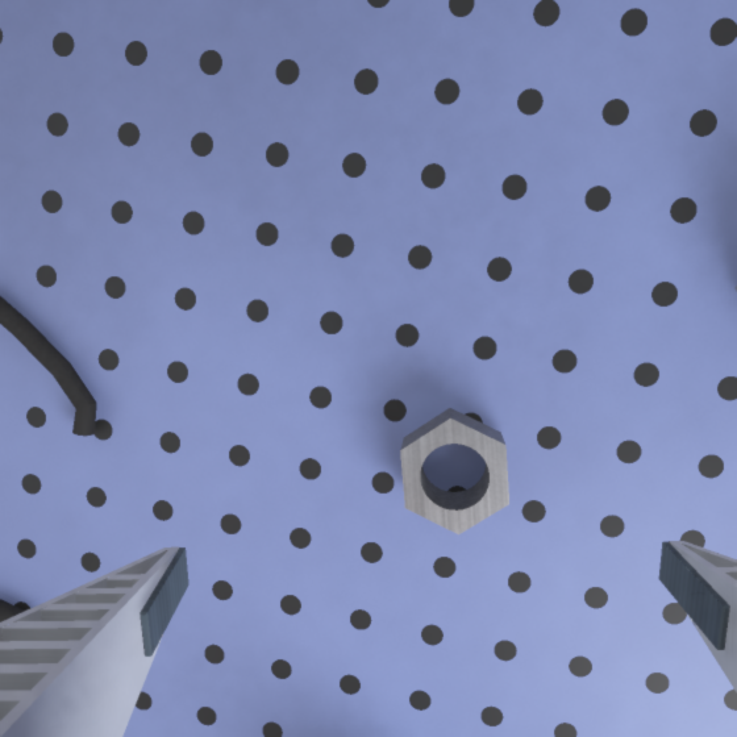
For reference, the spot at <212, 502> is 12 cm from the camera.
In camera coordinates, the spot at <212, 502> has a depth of 12 cm.
